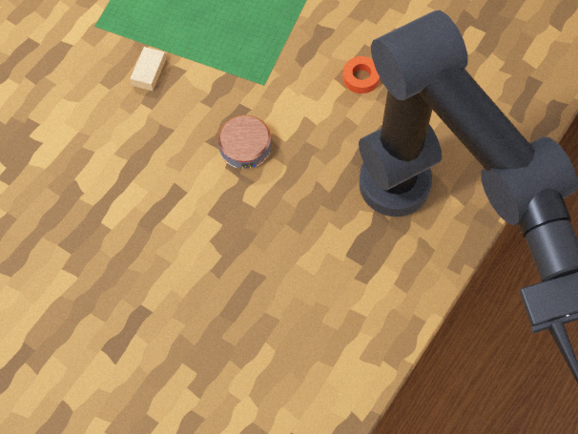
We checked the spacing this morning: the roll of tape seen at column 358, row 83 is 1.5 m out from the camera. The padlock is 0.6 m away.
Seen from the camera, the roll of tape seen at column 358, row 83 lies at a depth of 1.5 m.
